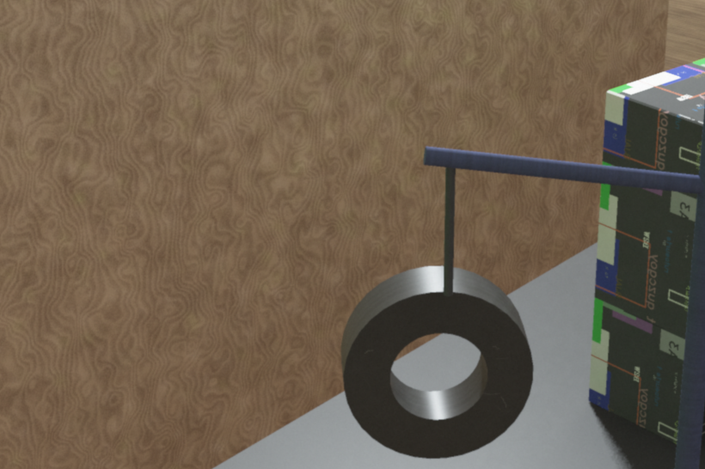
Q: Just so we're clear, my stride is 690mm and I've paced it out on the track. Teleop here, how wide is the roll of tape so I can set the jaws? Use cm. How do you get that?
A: Distance from the camera ≈ 60.9 cm
Edges: (343, 380), (528, 343)
Size in pixels = √((528 - 343)² + (380 - 343)²) = 189 px
Focal length ≈ 1880 px
Real size = distance from the camera · size in pixels / focal length = 60.9 · 189 / 1880 = 6.1 cm
